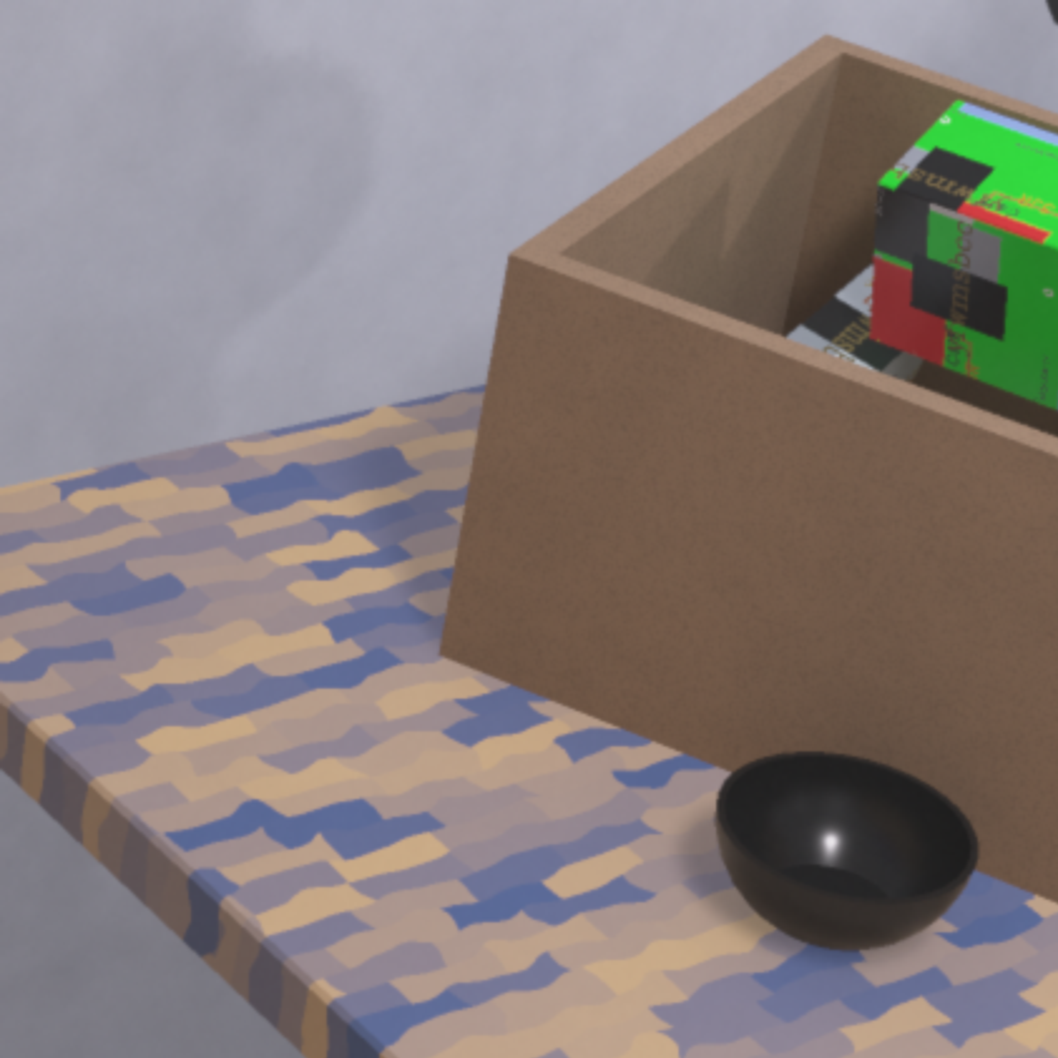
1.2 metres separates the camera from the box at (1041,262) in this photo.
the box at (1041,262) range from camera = 1.2 metres.
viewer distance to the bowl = 1.1 metres.
